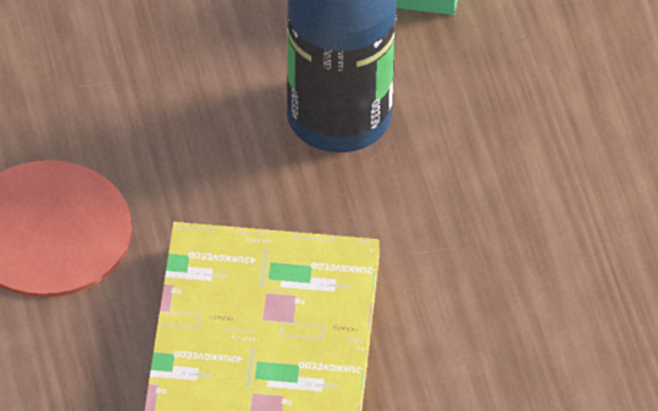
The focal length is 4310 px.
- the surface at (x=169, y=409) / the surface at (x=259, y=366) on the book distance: 0.06 m
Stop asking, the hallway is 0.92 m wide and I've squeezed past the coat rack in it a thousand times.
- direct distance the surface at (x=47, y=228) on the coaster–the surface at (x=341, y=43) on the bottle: 0.21 m
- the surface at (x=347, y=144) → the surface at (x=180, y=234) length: 0.13 m
